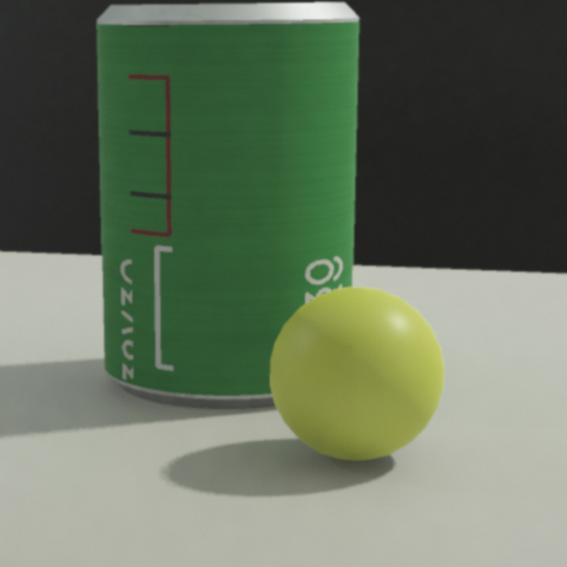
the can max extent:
10.9 centimetres
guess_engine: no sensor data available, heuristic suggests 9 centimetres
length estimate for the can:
10.9 centimetres
